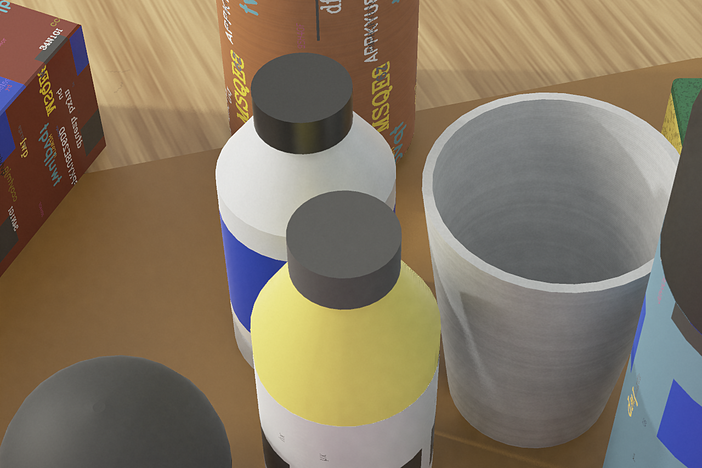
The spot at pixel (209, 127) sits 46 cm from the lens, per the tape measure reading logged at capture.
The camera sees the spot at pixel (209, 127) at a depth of 46 cm.
